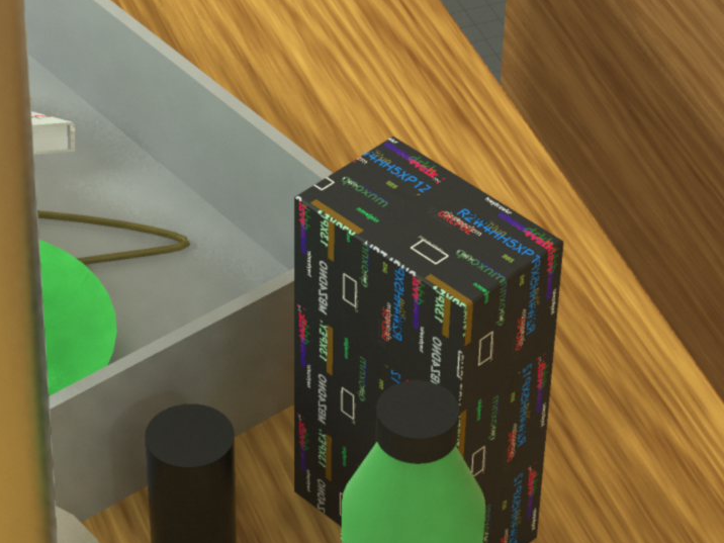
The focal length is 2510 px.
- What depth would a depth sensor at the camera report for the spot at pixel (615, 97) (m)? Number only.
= 1.61
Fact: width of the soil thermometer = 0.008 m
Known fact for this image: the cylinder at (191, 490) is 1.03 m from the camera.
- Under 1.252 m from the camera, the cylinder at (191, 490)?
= Yes
